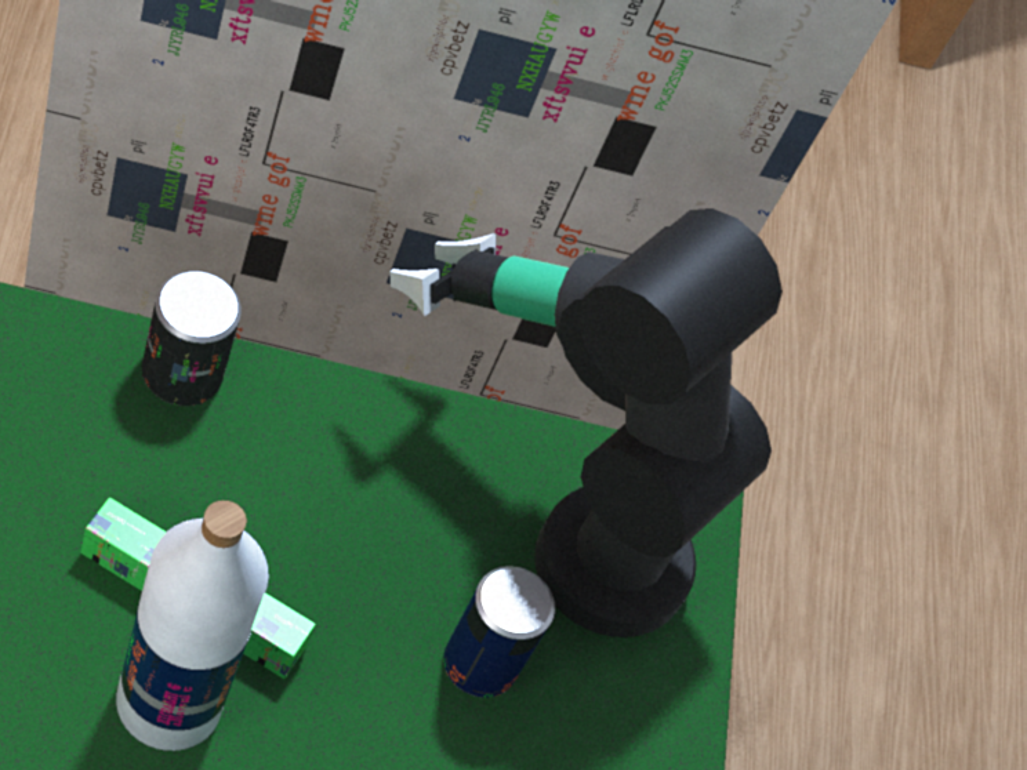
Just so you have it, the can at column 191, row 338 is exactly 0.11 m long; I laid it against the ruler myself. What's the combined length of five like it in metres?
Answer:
0.55 m
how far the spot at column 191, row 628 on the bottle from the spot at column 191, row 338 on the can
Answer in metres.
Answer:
0.32 m
